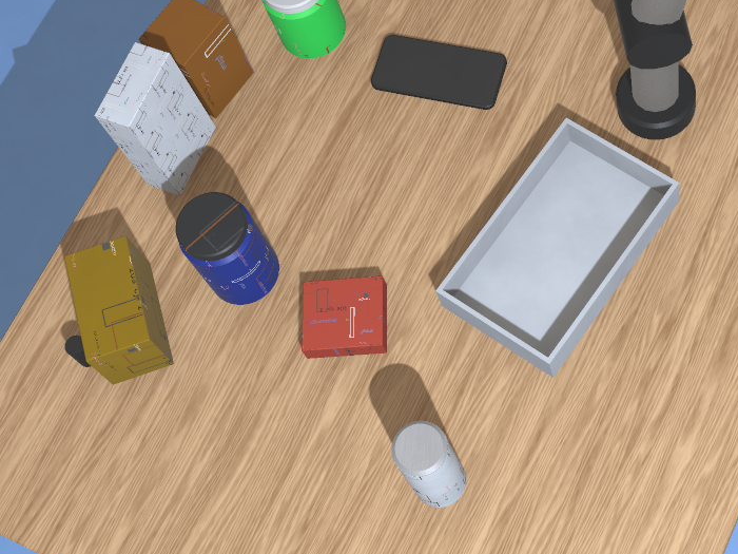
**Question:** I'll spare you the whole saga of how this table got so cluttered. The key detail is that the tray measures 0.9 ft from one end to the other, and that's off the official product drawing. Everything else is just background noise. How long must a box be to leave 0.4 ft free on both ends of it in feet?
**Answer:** 1.7

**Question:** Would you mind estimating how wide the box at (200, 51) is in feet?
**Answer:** 0.3

